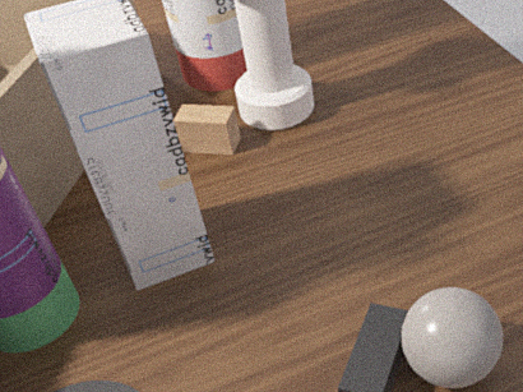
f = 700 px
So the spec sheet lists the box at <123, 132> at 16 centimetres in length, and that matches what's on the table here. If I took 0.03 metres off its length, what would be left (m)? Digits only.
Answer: 0.13
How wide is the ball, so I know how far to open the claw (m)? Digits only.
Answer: 0.047
